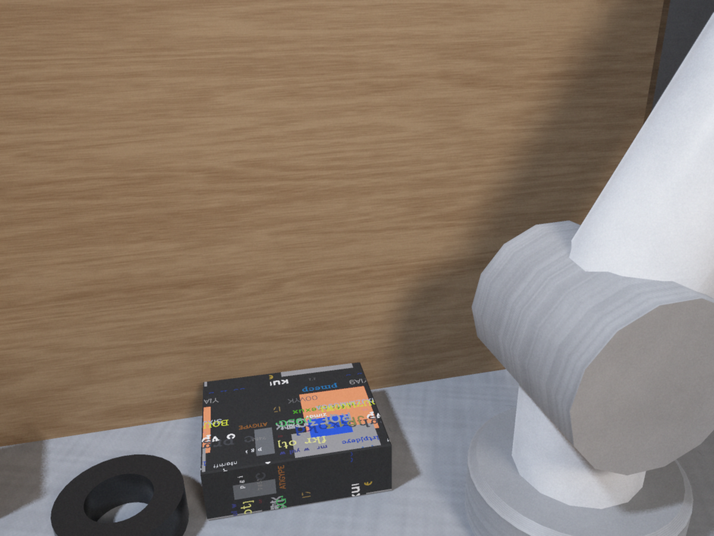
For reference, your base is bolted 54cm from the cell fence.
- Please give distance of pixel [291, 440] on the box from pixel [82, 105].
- 19cm
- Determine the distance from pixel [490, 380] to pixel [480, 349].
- 2cm
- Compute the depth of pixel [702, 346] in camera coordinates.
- 23cm
